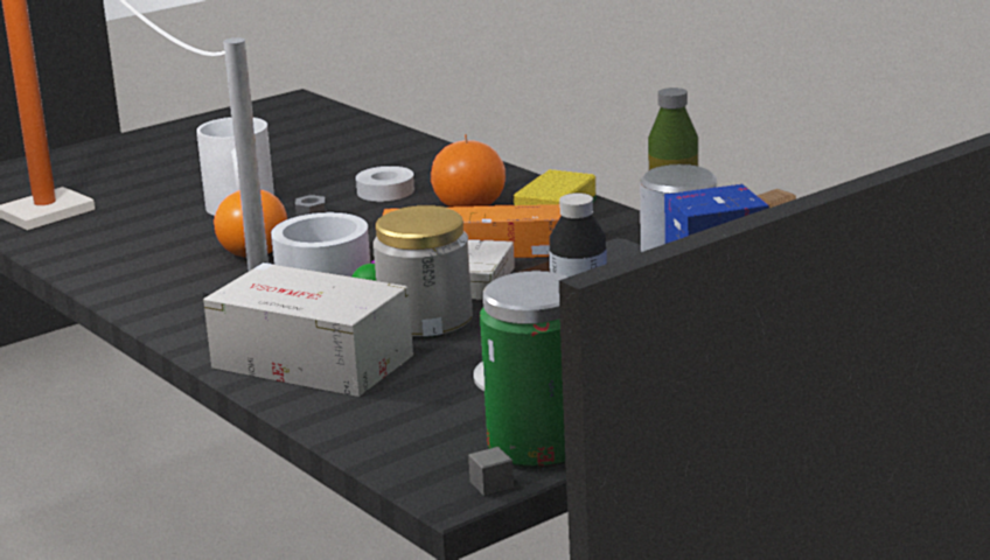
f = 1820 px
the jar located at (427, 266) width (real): 0.09 m.
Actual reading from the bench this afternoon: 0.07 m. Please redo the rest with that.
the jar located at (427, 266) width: 0.07 m.
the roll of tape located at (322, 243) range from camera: 1.45 m.
